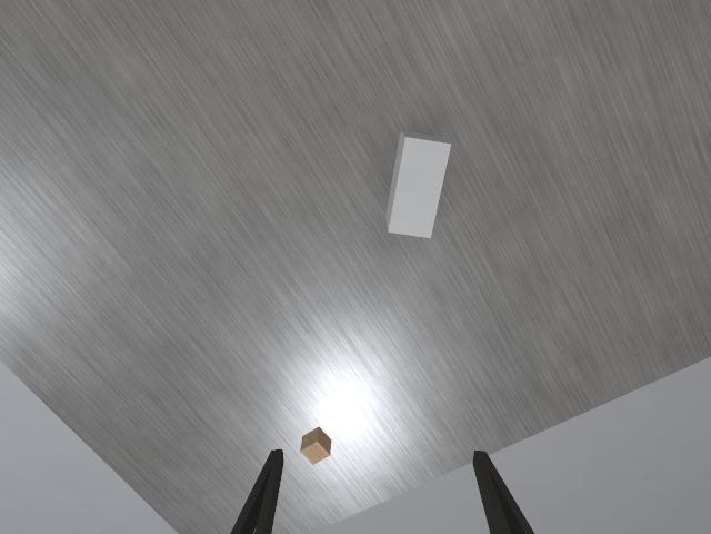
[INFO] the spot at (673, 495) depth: 142 cm.
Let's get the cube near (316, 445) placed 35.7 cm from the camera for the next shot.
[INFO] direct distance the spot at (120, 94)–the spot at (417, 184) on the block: 26.4 cm.
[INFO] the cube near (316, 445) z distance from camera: 51.2 cm.
